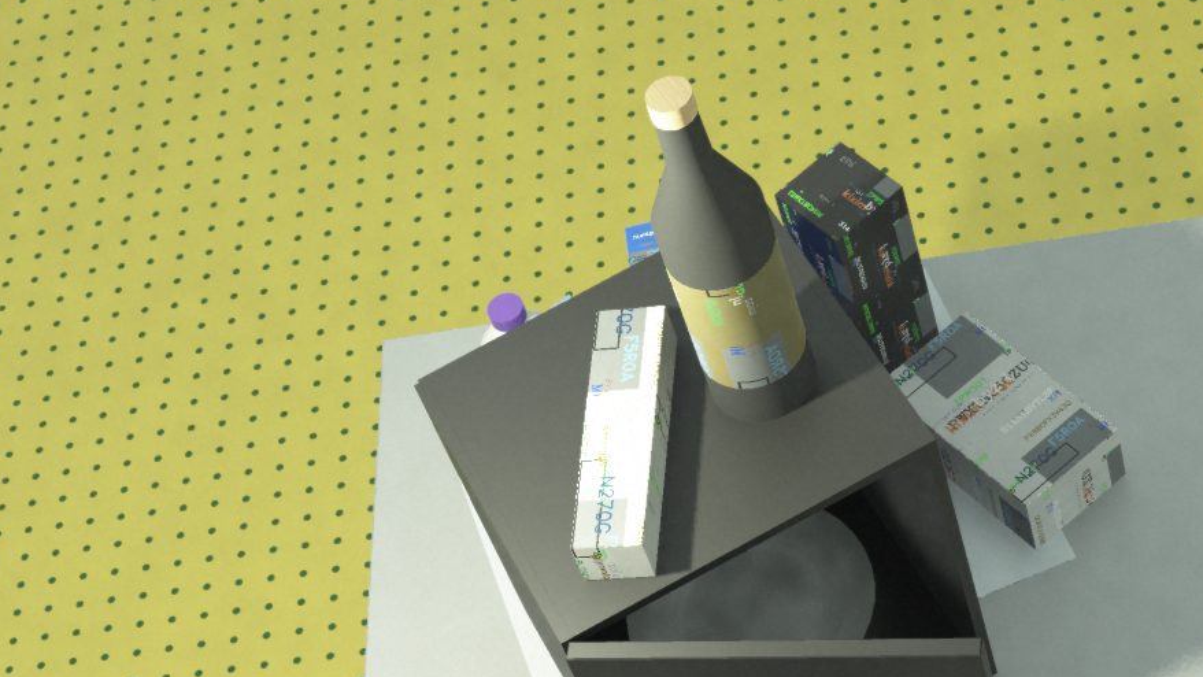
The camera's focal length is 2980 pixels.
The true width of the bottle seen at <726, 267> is 0.07 meters.
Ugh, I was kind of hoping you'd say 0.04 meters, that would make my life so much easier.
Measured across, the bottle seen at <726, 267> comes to 0.07 meters.
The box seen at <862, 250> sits 2.32 meters from the camera.
